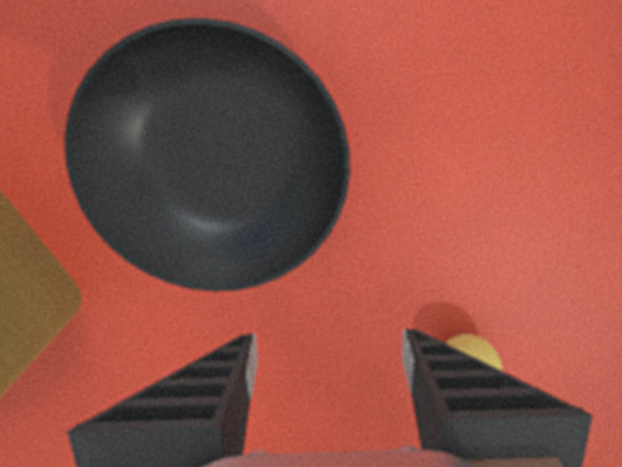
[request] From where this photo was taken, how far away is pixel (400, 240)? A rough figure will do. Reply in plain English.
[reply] That's 28 centimetres.
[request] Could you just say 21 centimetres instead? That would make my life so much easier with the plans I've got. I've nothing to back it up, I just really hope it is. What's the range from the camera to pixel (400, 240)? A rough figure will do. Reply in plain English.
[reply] The camera is 28 centimetres from pixel (400, 240).
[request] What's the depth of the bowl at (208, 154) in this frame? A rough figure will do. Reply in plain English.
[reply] I'd estimate 26 centimetres.
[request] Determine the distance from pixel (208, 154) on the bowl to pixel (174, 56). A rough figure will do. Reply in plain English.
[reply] Estimated: 6 centimetres.
